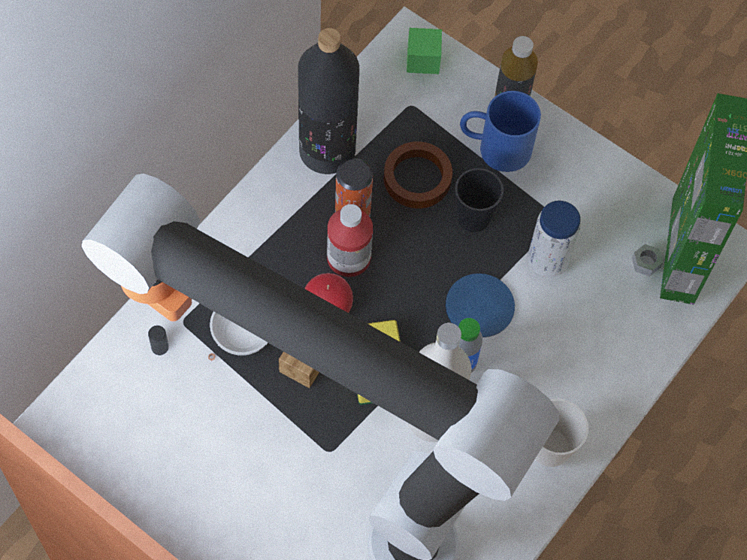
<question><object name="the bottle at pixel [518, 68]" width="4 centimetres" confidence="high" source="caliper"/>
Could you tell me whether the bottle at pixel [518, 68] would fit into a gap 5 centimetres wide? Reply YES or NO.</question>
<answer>YES.</answer>
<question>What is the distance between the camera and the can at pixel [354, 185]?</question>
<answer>171 centimetres.</answer>
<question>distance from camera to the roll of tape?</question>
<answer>182 centimetres.</answer>
